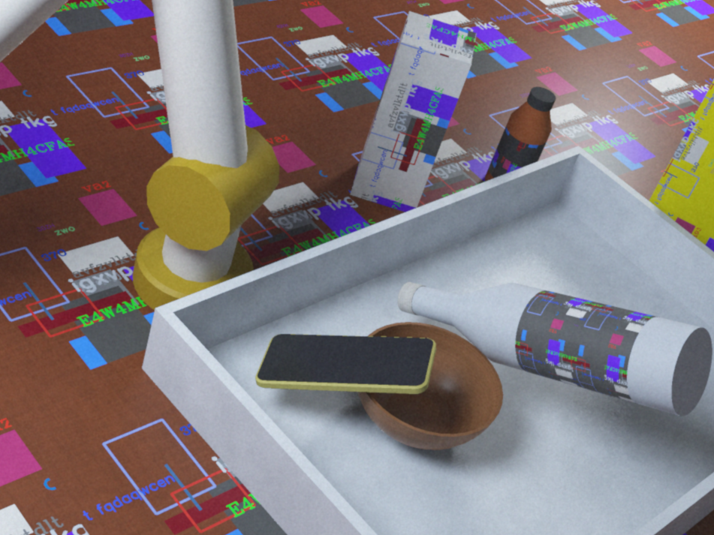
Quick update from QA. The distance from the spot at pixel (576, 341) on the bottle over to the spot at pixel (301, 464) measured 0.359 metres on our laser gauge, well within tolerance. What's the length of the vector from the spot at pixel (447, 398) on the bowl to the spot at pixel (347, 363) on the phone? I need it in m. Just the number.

0.177

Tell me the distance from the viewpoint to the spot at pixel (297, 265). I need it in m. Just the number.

1.539

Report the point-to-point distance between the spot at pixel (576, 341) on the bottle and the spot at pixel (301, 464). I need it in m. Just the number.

0.359

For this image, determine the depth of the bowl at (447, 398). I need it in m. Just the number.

1.553

